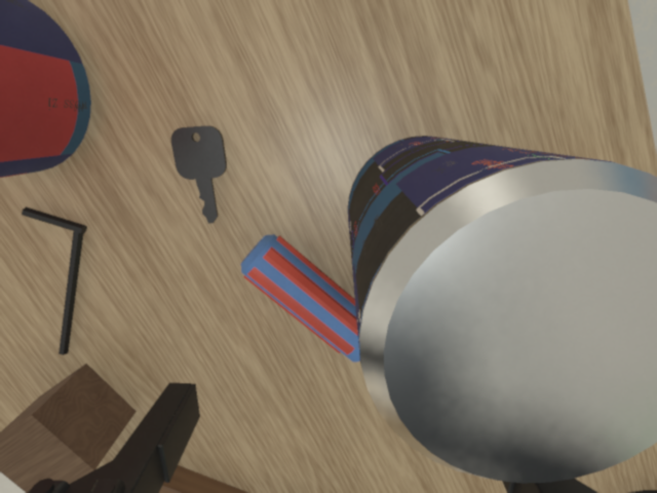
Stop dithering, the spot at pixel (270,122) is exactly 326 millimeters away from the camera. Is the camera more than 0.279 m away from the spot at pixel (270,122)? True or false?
True
